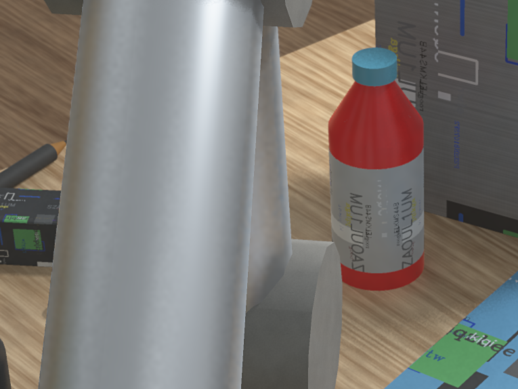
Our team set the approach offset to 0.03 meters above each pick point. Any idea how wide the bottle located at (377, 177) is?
0.06 meters

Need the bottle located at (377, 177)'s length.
0.17 meters

